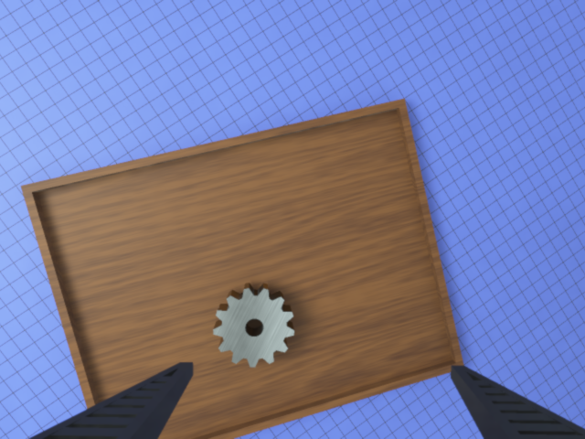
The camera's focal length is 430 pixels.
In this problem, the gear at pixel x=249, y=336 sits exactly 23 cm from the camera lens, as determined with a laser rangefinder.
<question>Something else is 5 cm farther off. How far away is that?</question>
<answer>28 cm.</answer>
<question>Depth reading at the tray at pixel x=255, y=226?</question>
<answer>24.3 cm.</answer>
